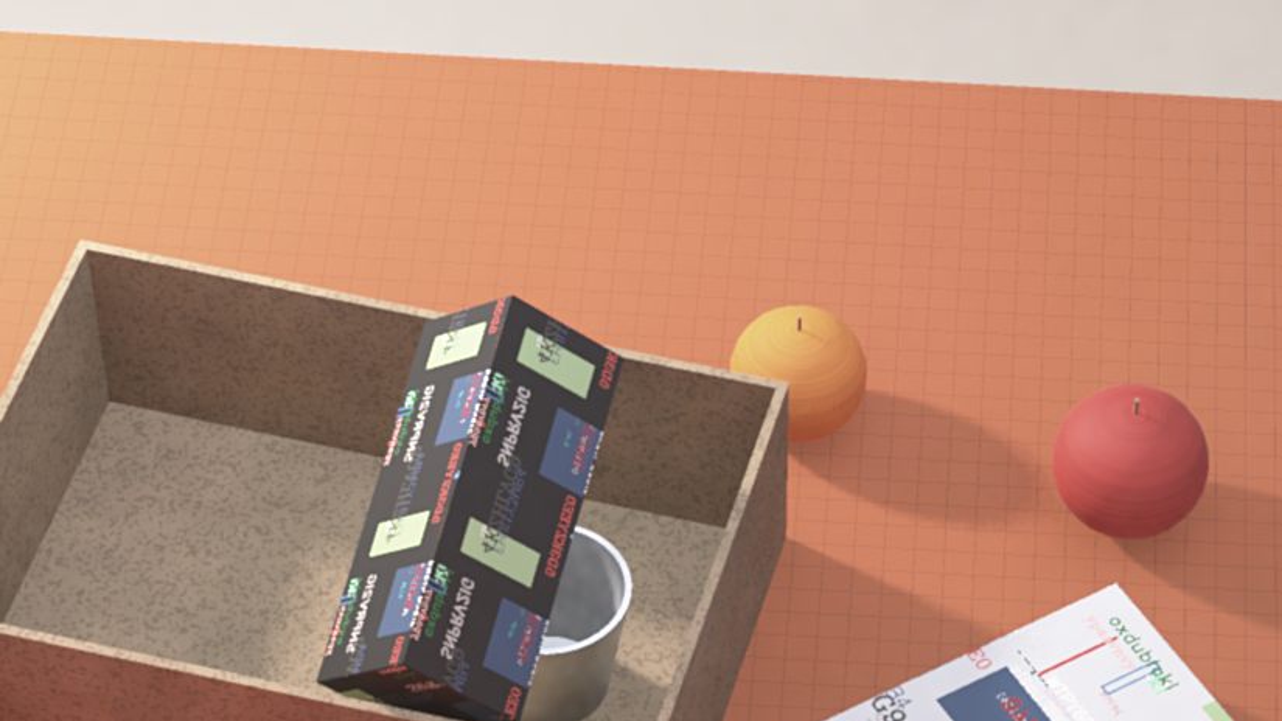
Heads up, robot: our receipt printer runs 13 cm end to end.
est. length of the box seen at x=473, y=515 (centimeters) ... 21
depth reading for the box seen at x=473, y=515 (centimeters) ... 227
